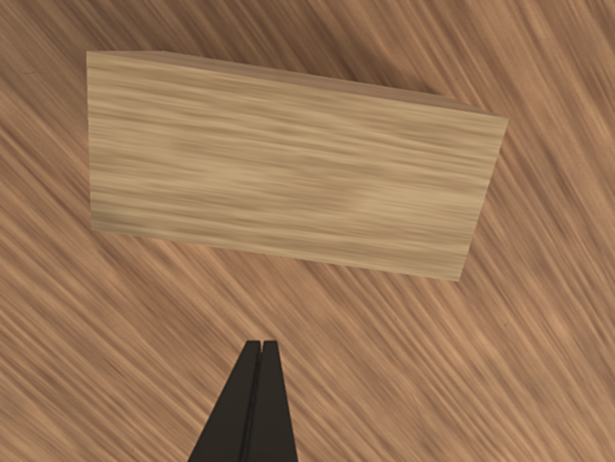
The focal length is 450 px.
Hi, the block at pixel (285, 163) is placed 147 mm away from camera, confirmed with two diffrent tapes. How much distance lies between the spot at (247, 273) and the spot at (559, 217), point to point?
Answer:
164 mm
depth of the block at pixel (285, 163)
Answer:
147 mm
